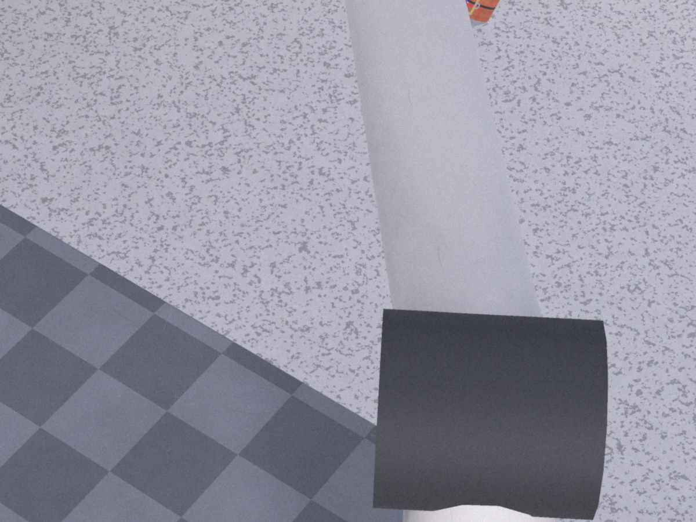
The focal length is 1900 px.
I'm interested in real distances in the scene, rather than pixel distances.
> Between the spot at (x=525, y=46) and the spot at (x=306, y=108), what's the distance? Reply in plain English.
roughly 24 centimeters
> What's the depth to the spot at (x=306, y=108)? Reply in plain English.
Close to 187.2 centimeters.
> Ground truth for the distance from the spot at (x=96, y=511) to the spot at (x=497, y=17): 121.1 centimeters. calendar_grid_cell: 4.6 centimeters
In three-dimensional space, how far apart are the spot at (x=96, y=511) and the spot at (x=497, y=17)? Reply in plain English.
Based on your figure, 121.1 centimeters.
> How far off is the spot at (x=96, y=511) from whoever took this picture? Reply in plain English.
The camera is 83.7 centimeters from the spot at (x=96, y=511).
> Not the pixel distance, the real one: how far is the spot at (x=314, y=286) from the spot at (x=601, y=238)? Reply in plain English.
Straight line: 27.4 centimeters.
